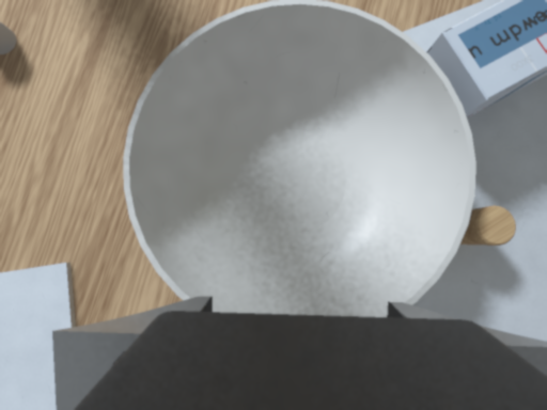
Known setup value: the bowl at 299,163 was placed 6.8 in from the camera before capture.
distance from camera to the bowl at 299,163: 6.8 in
